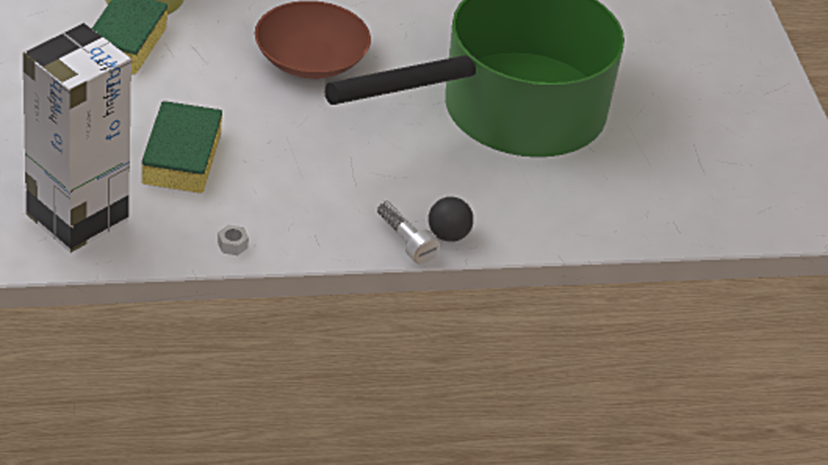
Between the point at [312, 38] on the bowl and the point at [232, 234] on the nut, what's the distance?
~0.32 m
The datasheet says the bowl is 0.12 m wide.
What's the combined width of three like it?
0.36 m
